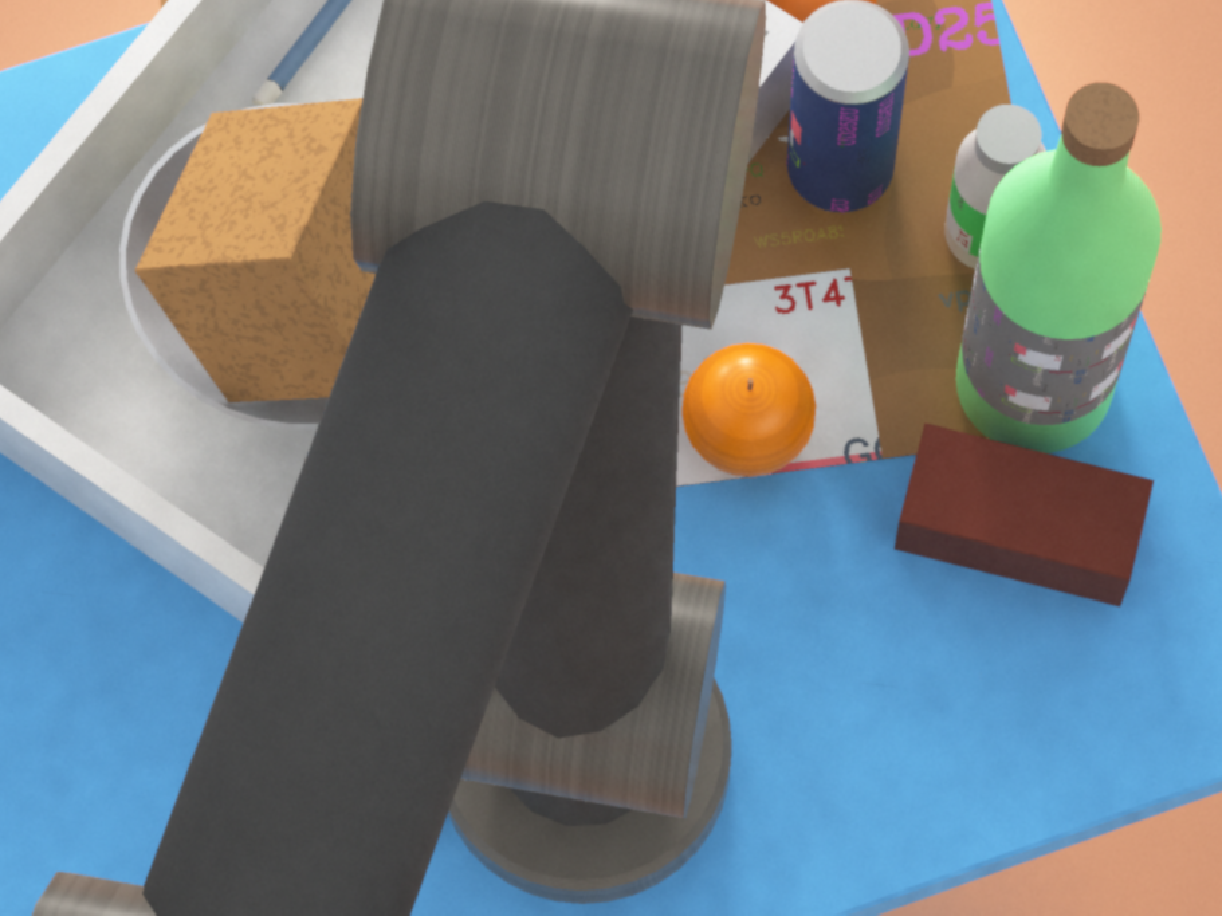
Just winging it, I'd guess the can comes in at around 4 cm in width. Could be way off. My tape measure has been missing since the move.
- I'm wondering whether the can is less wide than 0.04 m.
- nope
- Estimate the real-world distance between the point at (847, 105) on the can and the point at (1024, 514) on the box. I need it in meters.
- 0.21 m
